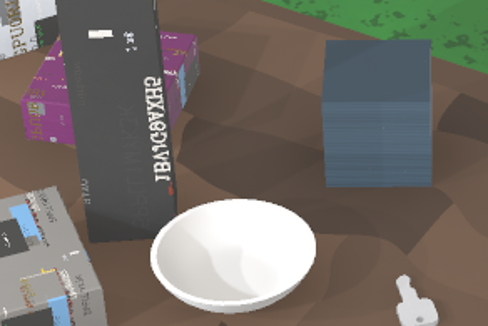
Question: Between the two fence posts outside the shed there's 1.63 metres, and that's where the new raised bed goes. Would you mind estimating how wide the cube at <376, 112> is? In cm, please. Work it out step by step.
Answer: Depth ≈ 114.1 cm
Edges: (323, 113), (432, 113)
Apparent size = 432 − 323 = 109 px
Focal length ≈ 2240 px
Physical size = depth × apparent size / focal length = 114.1 × 109 / 2240 = 5.6 cm
